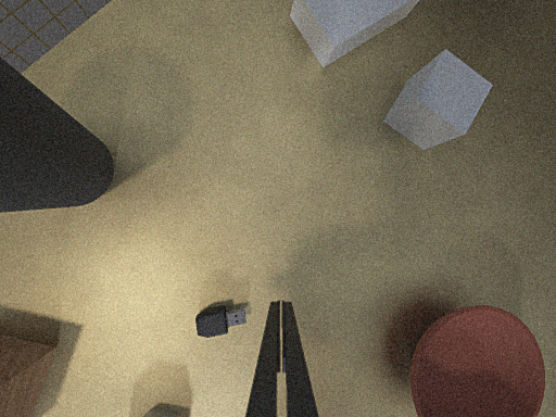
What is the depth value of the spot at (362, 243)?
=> The spot at (362, 243) sits about 196 mm away.
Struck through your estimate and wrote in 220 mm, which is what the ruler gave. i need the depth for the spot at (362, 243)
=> 220 mm, as you mentioned.
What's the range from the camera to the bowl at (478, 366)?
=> Depth: 225 mm.
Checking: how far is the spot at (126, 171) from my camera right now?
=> Depth: 197 mm.
